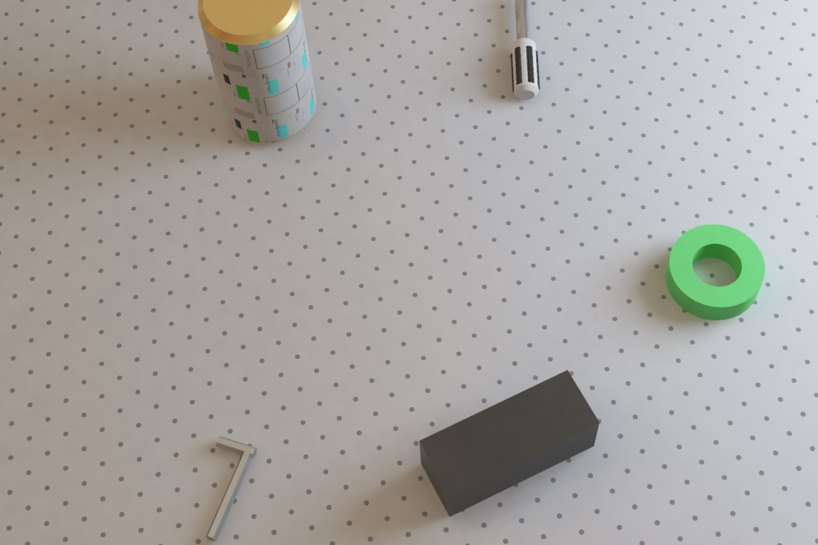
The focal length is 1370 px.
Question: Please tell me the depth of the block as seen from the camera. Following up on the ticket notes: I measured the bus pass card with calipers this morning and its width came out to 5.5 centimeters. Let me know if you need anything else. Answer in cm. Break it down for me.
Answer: Real size ≈ 5.1 cm
Endpoints: (492, 406), (527, 478)
Size in the image = √((527 - 492)² + (478 - 406)²) = 80 px
Distance = focal length × real size / size in the image = 1370 × 5.1 / 80 = 87.3 cm
